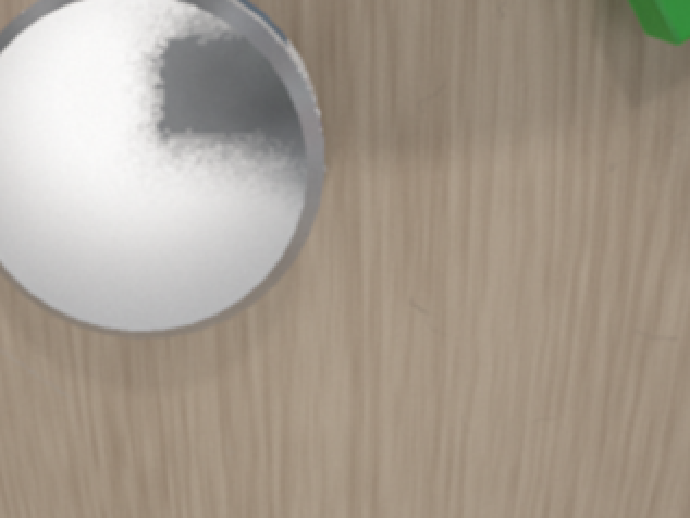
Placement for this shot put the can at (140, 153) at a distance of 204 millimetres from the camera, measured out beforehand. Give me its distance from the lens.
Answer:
204 millimetres
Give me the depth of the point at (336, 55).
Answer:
approx. 235 millimetres
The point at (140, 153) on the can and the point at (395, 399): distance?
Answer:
approx. 110 millimetres
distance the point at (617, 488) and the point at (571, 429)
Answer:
approx. 30 millimetres
